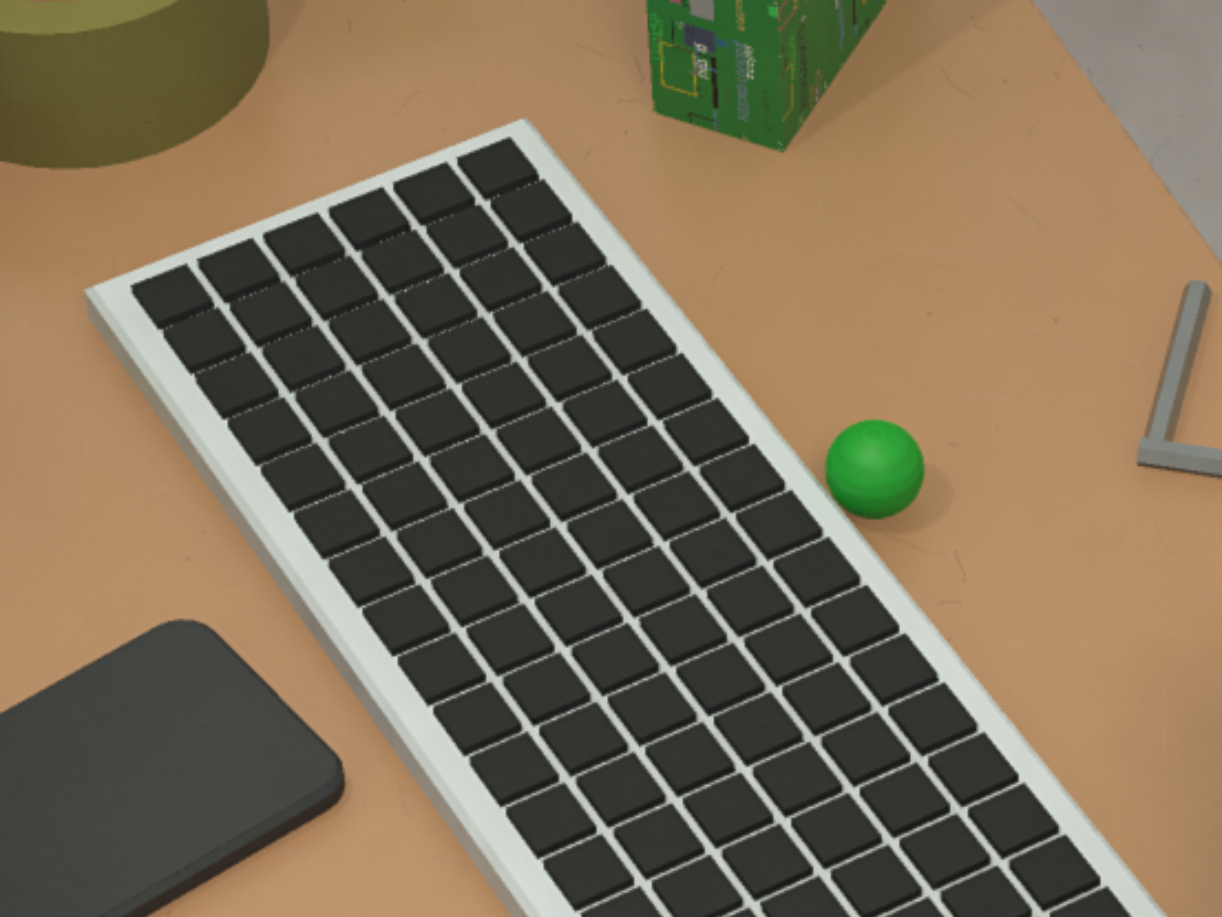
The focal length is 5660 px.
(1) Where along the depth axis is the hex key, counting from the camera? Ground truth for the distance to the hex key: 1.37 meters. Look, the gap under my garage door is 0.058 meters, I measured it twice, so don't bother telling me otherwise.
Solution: 1.37 meters
